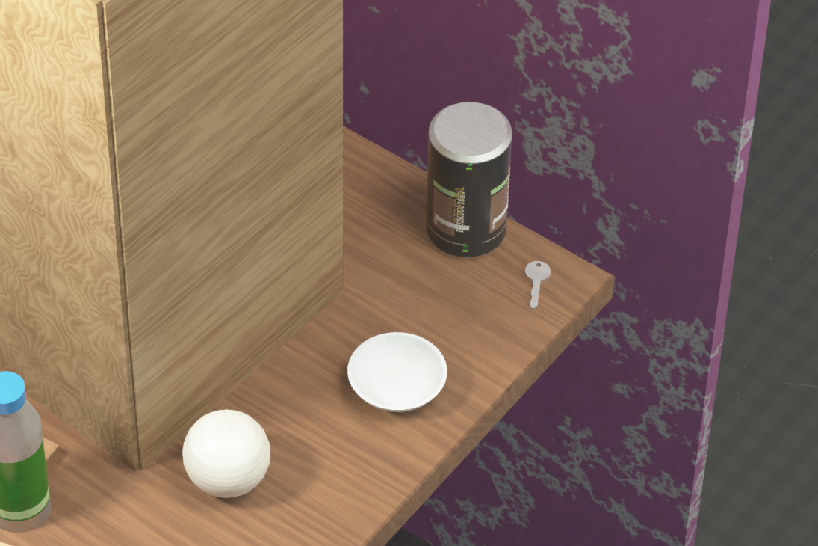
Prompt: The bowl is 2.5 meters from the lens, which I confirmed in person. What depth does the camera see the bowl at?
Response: 2.5 meters

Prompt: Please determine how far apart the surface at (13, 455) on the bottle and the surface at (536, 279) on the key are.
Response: 0.48 meters

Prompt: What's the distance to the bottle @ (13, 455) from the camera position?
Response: 2.33 meters

